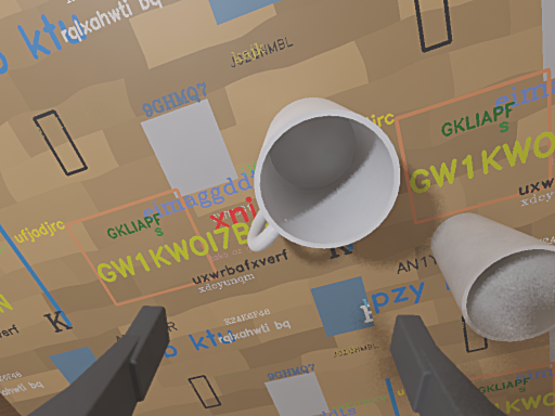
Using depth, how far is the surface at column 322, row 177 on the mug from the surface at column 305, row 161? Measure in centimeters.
Measured point to point, the surface at column 322, row 177 on the mug and the surface at column 305, row 161 are 2 centimeters apart.

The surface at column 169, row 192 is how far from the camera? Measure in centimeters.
Along the camera's viewing axis, the surface at column 169, row 192 is 28 centimeters out.

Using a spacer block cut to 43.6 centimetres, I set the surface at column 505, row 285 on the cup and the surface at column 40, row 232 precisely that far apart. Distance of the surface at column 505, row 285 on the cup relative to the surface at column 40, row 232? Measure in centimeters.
The 3D distance between the surface at column 505, row 285 on the cup and the surface at column 40, row 232 comes to 43.6 centimeters.

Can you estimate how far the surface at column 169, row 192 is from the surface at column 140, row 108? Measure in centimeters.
Measured point to point, the surface at column 140, row 108 and the surface at column 169, row 192 are 7.6 centimeters apart.

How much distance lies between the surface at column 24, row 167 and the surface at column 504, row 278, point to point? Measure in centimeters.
Going straight from the surface at column 24, row 167 to the surface at column 504, row 278 covers 44.2 centimeters.

